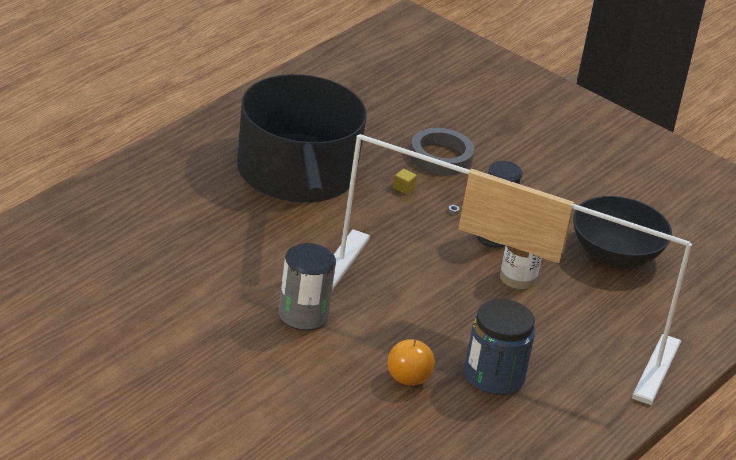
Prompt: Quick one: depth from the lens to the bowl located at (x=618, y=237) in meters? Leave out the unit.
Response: 3.45

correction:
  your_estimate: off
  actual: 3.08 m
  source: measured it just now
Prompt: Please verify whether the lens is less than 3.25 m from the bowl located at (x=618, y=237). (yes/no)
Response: Yes.

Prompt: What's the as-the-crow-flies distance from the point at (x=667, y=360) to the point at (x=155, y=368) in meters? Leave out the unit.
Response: 0.67

